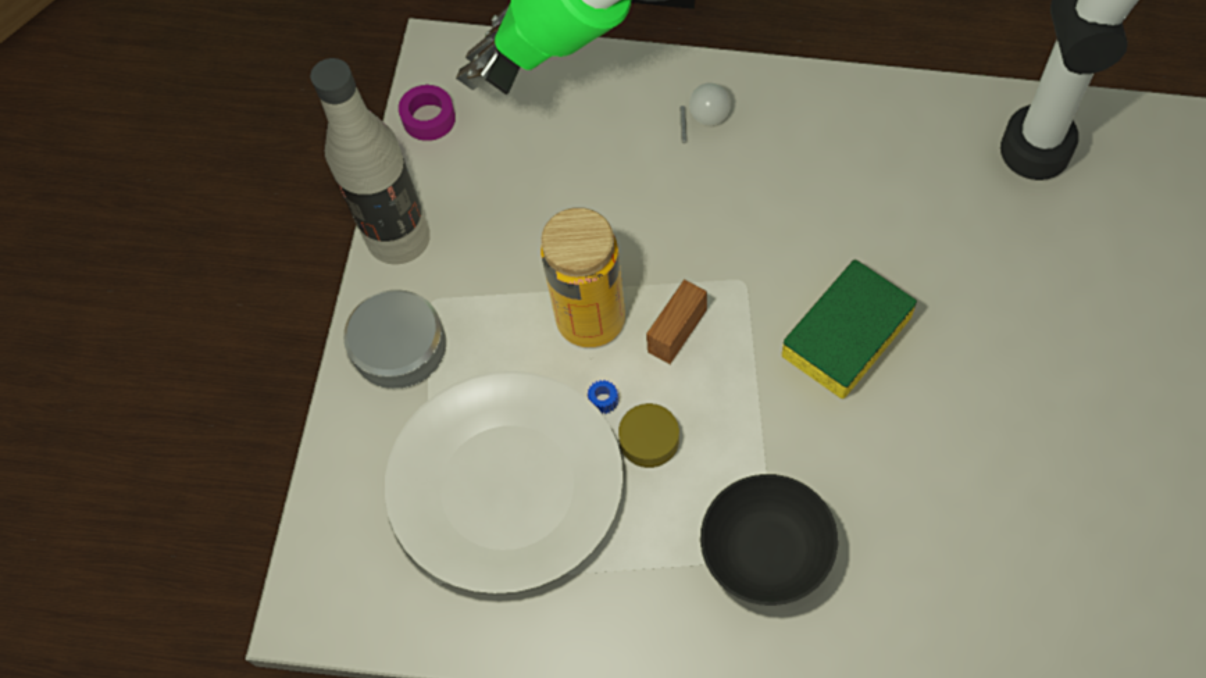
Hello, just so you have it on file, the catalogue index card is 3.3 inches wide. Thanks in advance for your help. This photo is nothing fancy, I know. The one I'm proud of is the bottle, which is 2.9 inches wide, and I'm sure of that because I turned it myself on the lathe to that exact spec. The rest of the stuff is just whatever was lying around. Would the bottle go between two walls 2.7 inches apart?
No
